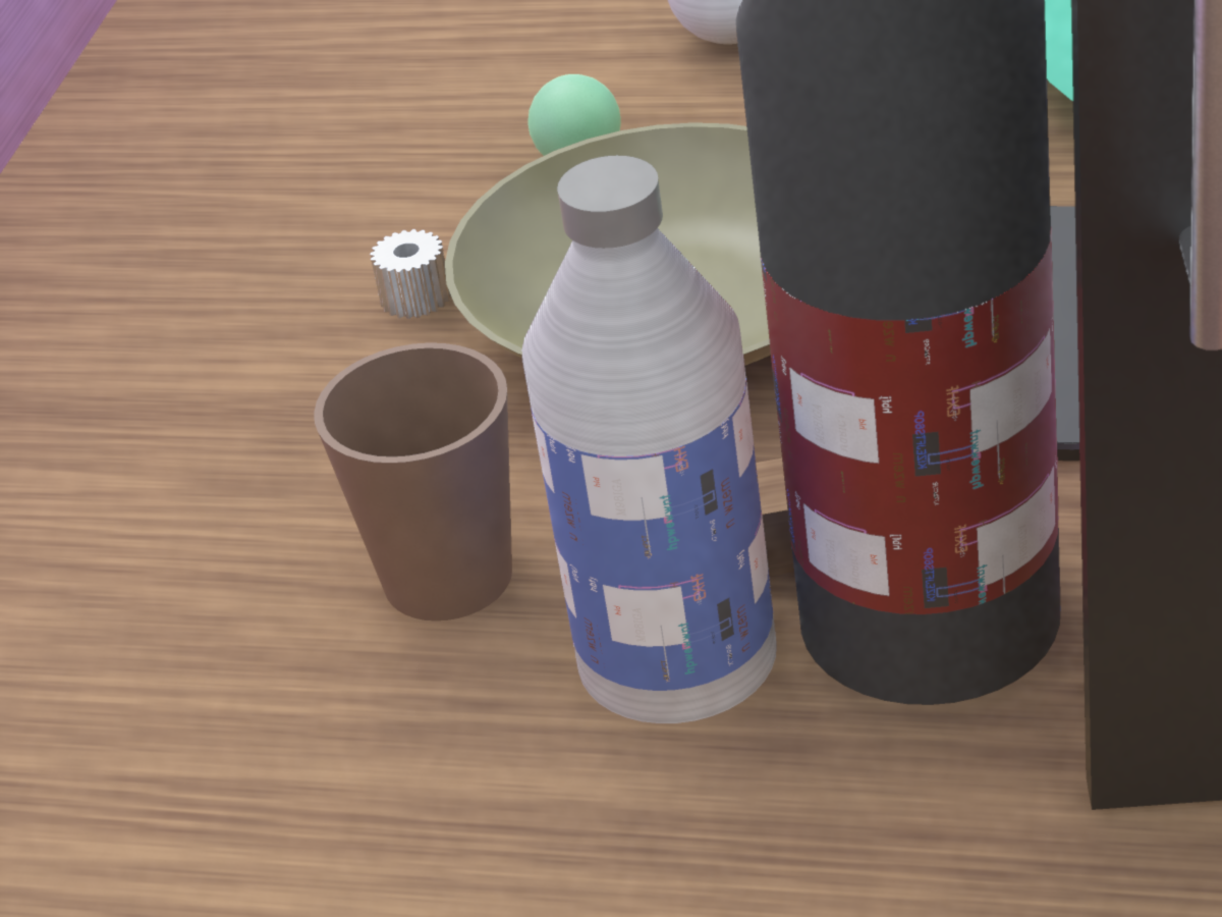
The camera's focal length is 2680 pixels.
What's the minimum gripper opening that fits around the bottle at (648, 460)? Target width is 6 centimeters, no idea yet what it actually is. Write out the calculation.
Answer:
Depth ≈ 83.4 cm
Edges: (540, 456), (751, 421)
Span in pixels = √((751 − 540)² + (456 − 421)²) = 214 px
Physical span = depth × span in pixels / focal length = 83.4 × 214 / 2680 = 6.7 cm
